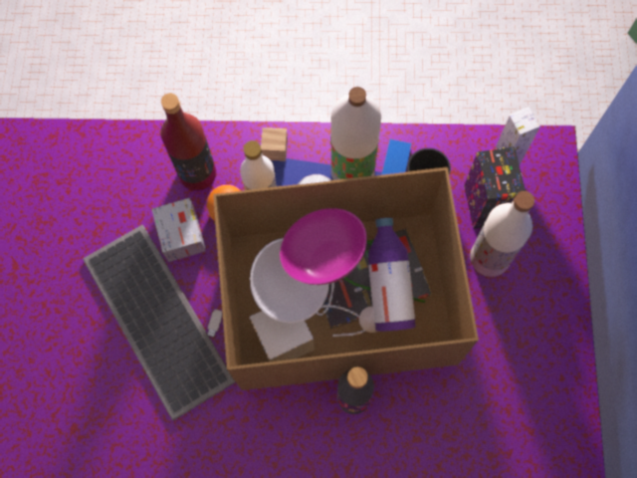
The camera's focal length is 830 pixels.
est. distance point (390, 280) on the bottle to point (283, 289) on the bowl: 0.19 m
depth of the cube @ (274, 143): 1.62 m
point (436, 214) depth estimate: 1.55 m
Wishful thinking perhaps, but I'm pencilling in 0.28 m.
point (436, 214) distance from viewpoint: 1.55 m
